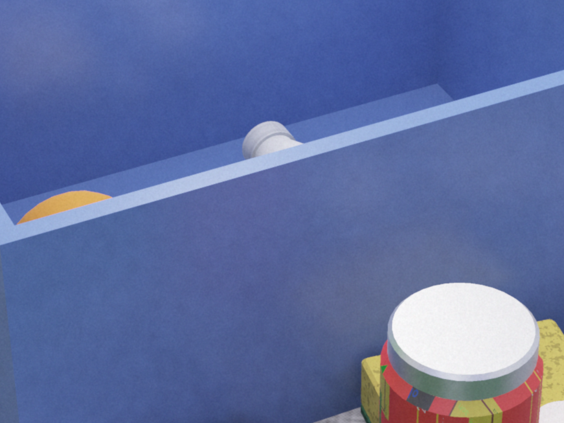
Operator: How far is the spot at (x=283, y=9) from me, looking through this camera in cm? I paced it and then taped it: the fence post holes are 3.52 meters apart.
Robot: 126 cm
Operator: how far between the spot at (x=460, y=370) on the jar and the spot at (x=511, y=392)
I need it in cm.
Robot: 2.8 cm
